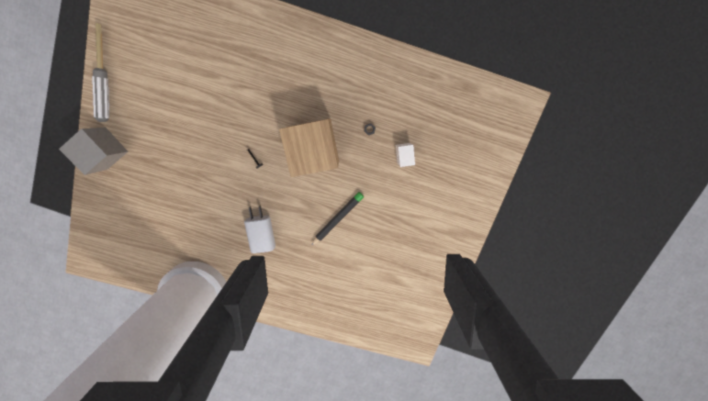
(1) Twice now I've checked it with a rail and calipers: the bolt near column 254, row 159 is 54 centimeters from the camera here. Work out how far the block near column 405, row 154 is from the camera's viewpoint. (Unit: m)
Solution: Approx. 0.519 m.
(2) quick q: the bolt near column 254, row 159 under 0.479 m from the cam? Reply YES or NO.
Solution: NO.
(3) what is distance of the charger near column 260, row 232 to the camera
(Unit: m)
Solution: Approx. 0.554 m.
